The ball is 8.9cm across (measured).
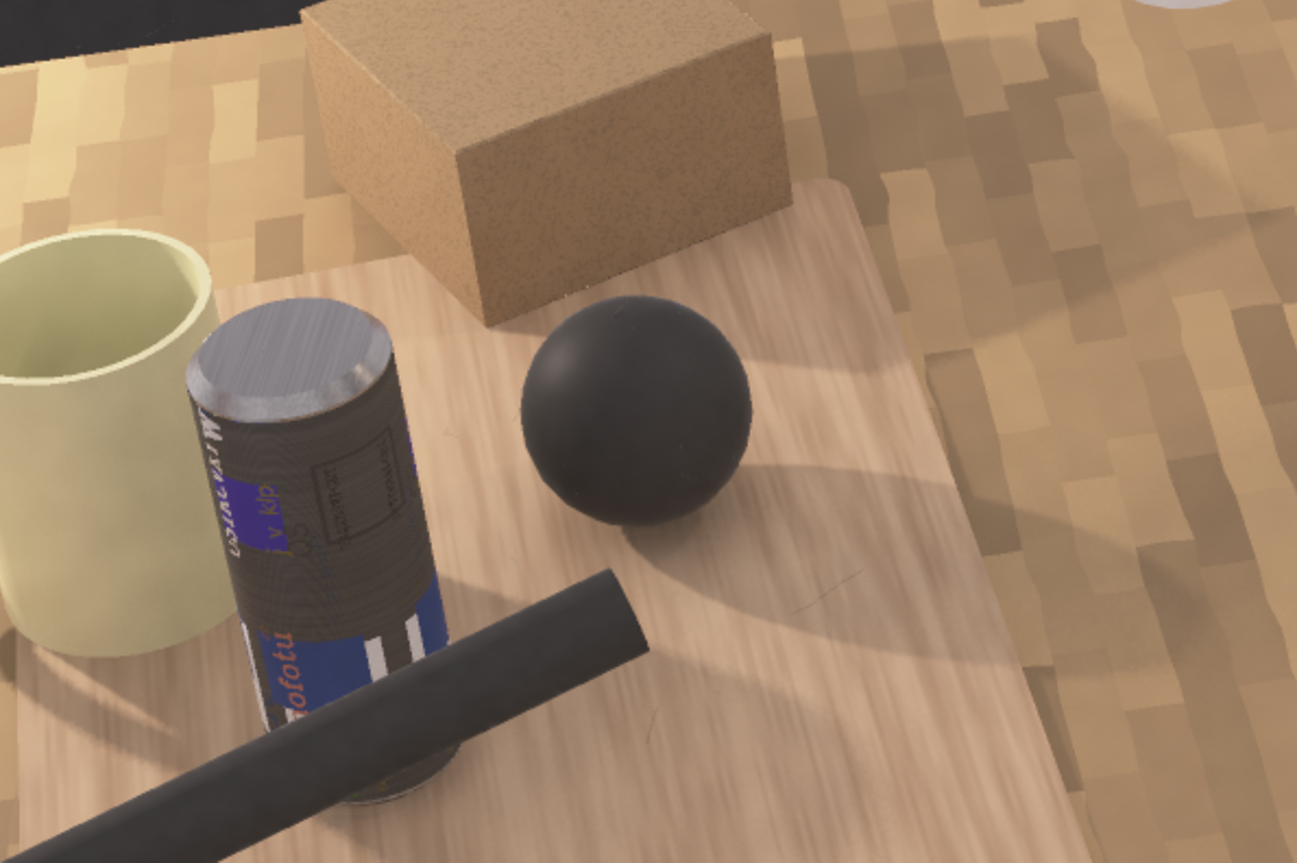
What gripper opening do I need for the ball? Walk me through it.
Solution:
True size ≈ 8.9 cm (from the question)
There's nothing to calculate: the width is 8.9 cm.
